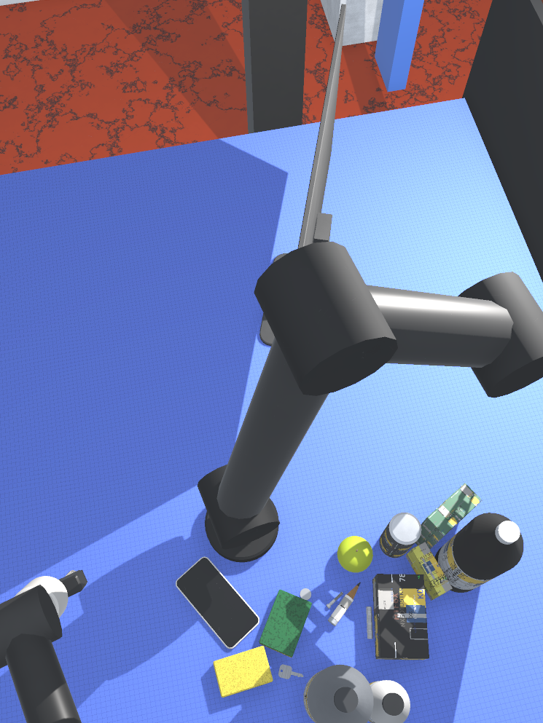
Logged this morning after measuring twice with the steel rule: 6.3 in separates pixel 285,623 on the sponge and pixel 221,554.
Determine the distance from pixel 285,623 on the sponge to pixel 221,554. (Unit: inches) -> 6.3
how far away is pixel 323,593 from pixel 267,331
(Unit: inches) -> 20.3
